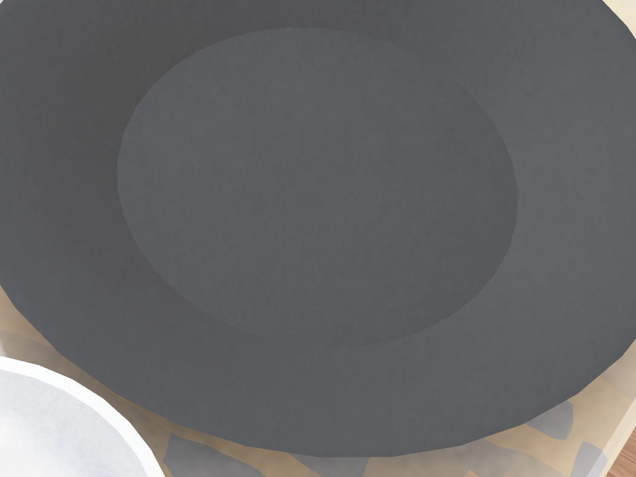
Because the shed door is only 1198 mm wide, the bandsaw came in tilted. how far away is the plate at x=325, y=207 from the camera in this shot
426 mm

